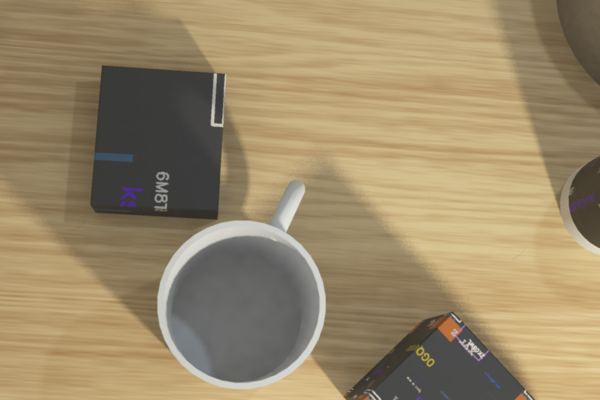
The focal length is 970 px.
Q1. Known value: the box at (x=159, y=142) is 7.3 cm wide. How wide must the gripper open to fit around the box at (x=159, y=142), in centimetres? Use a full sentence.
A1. The physical width of the box at (x=159, y=142) comes out to 7.3 cm.

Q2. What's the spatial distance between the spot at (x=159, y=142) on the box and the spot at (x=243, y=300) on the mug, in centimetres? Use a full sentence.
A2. The direct distance between the spot at (x=159, y=142) on the box and the spot at (x=243, y=300) on the mug works out to 10.7 cm.

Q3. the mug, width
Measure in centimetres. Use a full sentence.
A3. Measured across, the mug comes to 8.3 cm.

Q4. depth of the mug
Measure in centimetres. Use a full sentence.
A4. The camera sees the mug at a depth of 58 cm.

